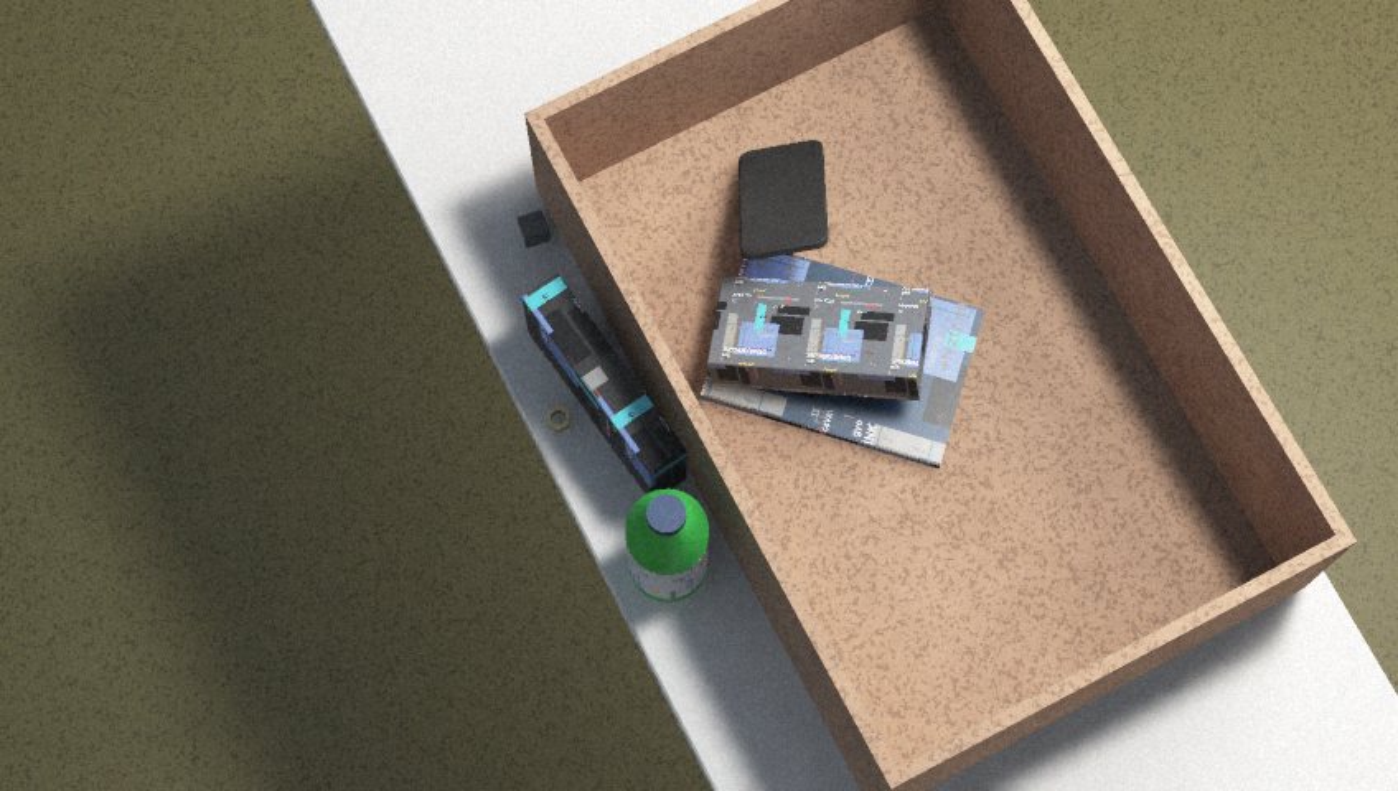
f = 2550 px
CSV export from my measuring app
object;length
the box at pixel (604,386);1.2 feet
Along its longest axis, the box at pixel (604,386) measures 1.2 feet.
